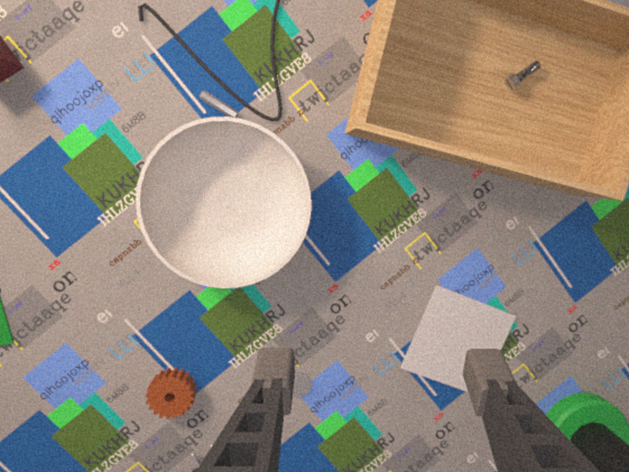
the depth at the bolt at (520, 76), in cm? 41 centimeters.
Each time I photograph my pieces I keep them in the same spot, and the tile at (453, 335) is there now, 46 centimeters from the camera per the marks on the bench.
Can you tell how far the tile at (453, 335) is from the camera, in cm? 46 centimeters.
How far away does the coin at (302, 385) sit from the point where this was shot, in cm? 46 centimeters.
